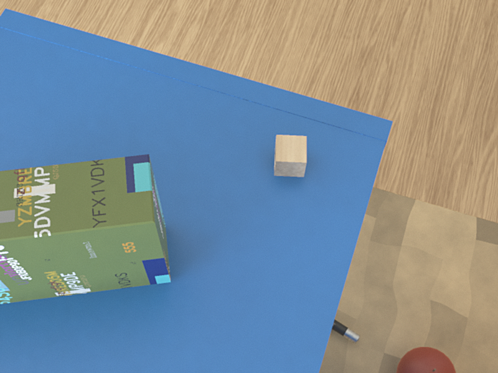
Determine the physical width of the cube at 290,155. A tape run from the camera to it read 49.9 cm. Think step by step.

Depth = 49.9 cm (from the question)
Endpoints: (274, 155), (306, 156)
Apparent span = sqrt((306 - 274)^2 + (156 - 155)^2) = 32 px
Focal length: about 670 px
Physical span = depth * apparent span / focal length = 49.9 * 32 / 670 = 2.4 cm
